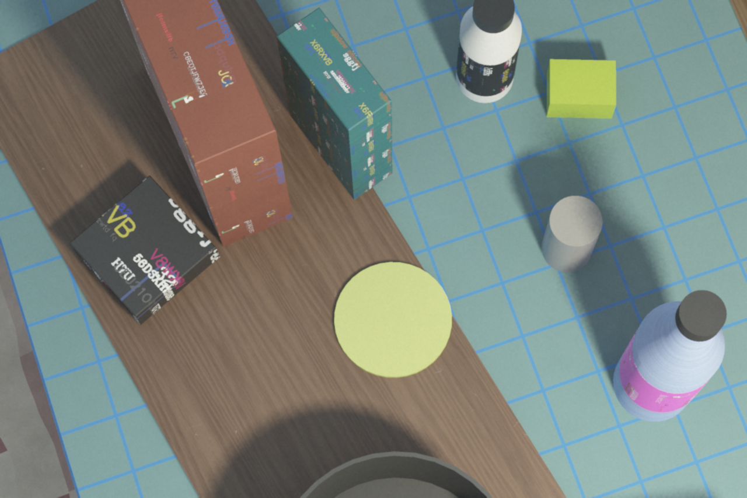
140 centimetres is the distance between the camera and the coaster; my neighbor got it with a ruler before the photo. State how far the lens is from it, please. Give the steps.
Depth = 140.0 cm (your figure)
There's nothing to calculate: the depth is 140.0 cm.
